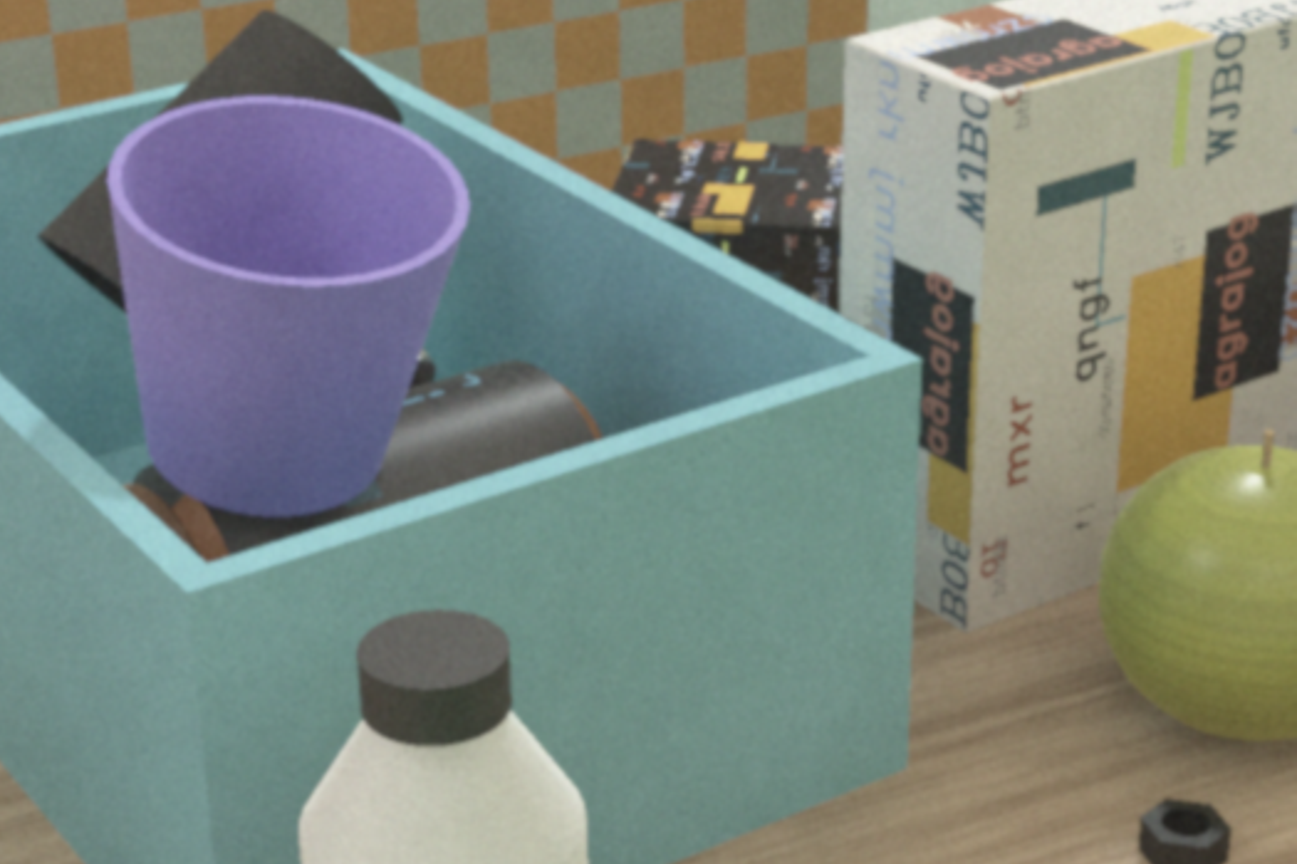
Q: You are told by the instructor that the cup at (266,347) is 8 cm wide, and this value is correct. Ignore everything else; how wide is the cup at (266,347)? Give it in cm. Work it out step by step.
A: True size ≈ 8.0 cm (your figure)
So the width is 8.0 cm.
